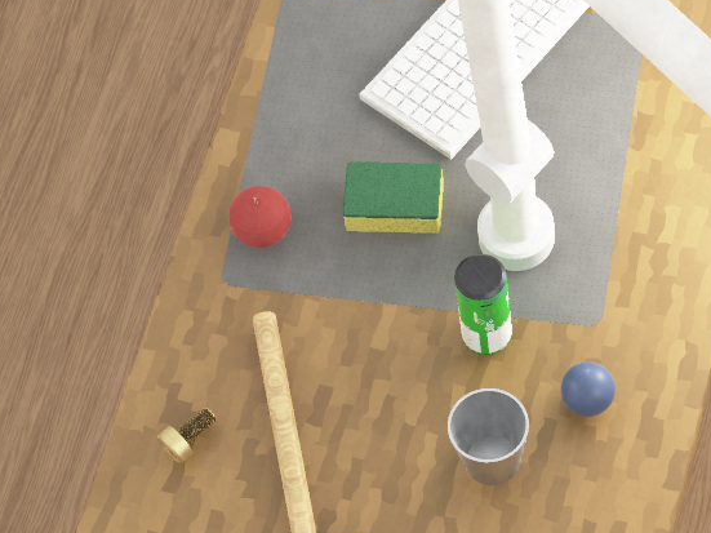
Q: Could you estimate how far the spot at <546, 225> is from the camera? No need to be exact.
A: Approx. 3 metres
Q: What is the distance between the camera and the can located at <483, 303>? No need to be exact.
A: Approx. 2.8 metres
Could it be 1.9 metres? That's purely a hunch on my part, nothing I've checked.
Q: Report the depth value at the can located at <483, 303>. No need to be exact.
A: Approx. 2.8 metres
